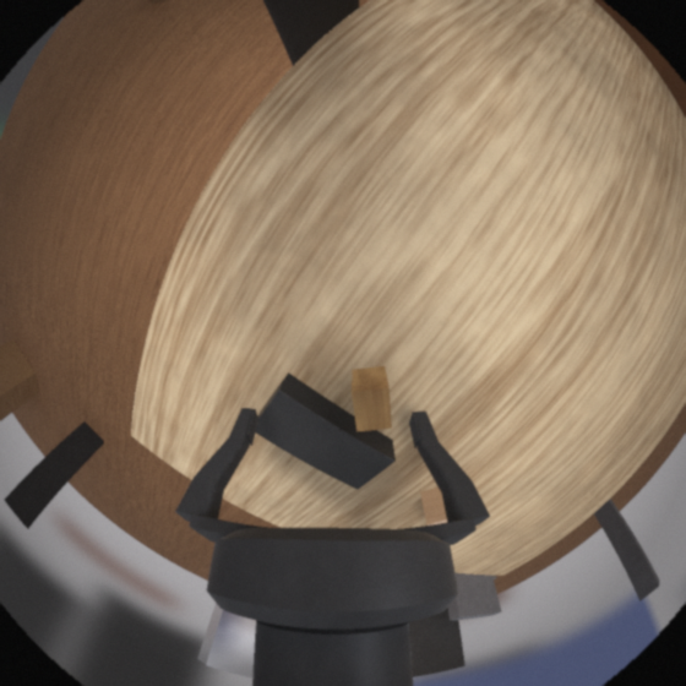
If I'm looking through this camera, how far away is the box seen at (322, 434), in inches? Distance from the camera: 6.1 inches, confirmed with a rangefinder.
6.1 inches
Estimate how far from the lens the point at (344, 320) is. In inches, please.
6 inches
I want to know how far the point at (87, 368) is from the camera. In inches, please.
46.2 inches
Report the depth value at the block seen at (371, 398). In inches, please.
5.5 inches
